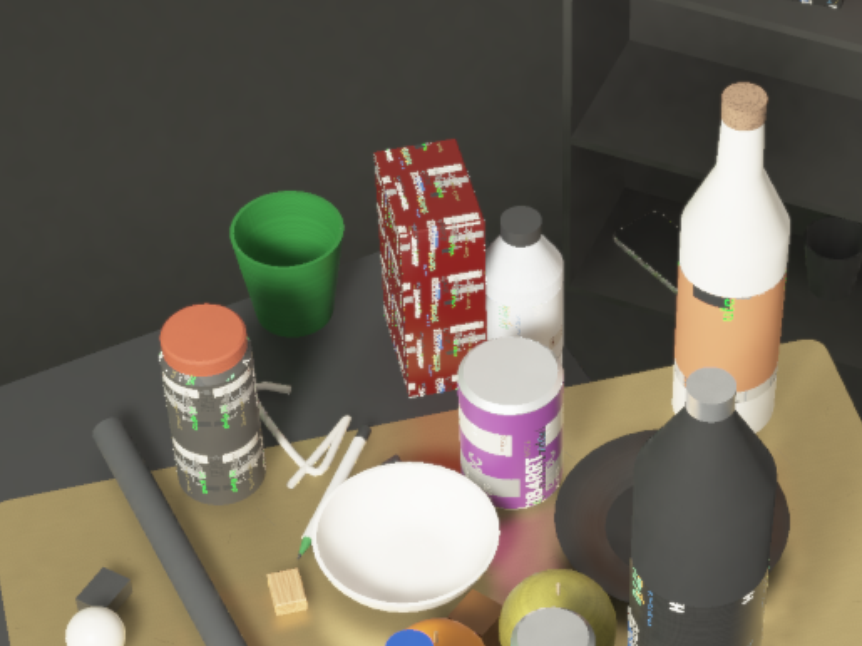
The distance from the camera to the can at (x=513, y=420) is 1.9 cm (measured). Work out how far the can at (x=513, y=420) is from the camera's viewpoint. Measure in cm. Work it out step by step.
1.9 cm can't be right, so I'll go by the picture.
True span ≈ 12.4 cm
Opposite edges: (510, 337), (510, 507)
Apparent span = 507 − 337 = 170 px
Focal length ≈ 2630 px
Distance from the camera = focal length × true span / apparent span = 2630 × 12.4 / 170 = 191.8 cm
